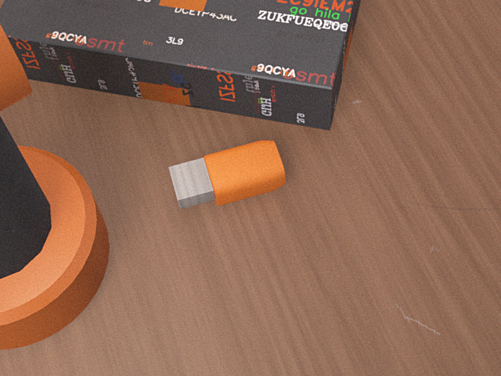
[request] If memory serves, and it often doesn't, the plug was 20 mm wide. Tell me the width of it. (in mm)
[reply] 24 mm.
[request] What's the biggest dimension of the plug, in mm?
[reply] 52 mm.
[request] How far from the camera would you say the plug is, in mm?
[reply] 377 mm.
